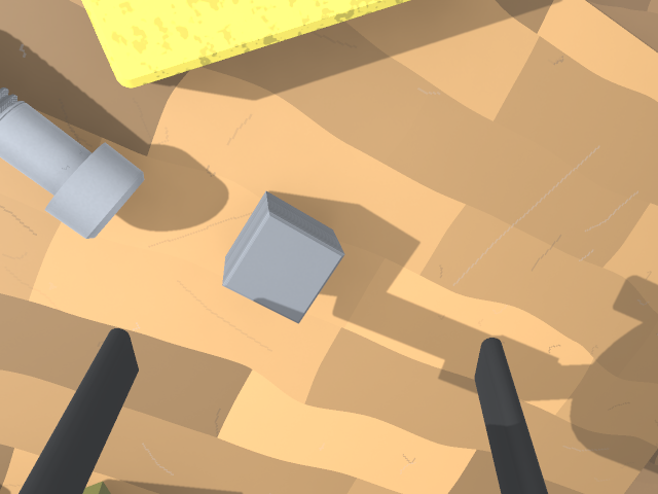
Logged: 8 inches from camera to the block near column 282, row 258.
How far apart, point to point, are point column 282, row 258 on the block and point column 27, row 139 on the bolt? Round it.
4 inches.
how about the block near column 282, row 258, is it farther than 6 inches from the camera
Yep.
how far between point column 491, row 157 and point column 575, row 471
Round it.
8 inches.
